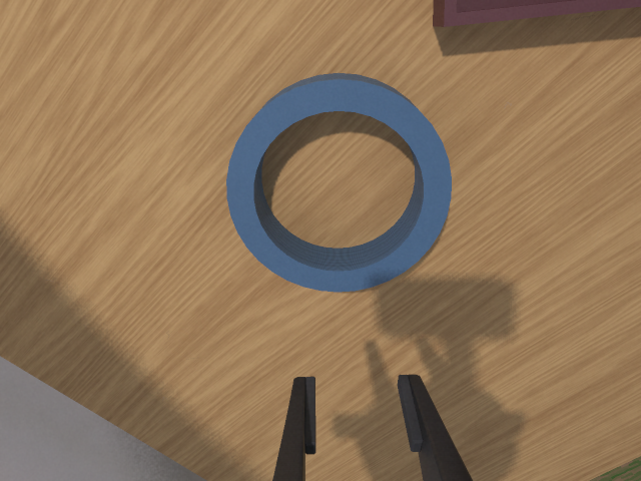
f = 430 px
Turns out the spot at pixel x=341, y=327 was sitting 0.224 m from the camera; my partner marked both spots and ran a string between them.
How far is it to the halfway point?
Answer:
Going by the figure you gave, it's 0.112 m.
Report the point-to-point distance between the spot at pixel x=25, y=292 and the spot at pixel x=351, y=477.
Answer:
0.219 m
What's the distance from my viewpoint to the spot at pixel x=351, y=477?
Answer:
It's 0.278 m away.
